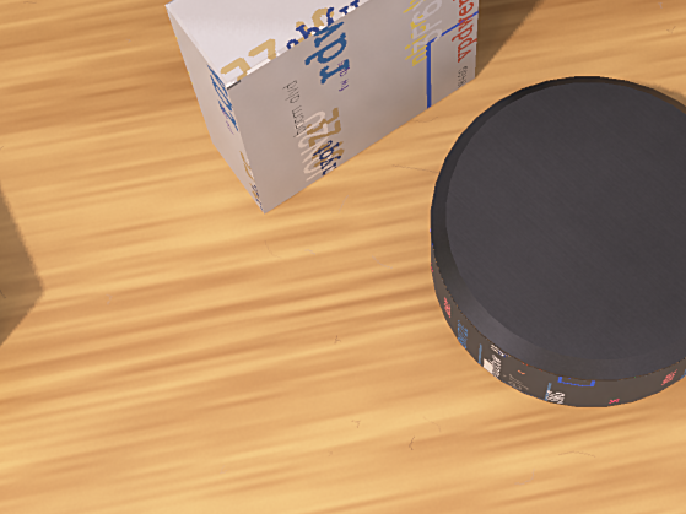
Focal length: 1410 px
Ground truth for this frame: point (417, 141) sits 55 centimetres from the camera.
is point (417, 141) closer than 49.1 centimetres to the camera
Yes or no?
No.

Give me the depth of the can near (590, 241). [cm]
48.1 centimetres.

